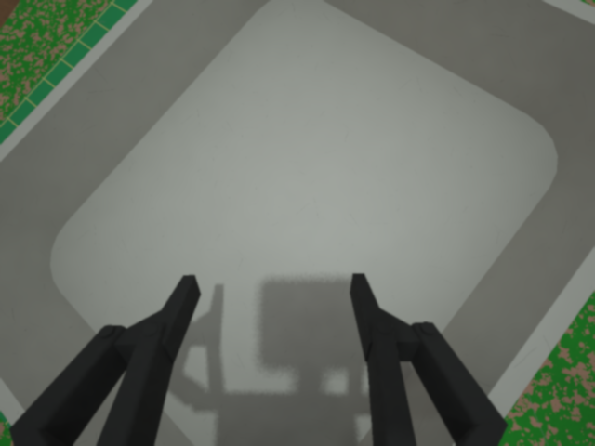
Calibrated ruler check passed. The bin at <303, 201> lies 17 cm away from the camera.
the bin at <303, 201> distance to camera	17 cm
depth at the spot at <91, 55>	14 cm
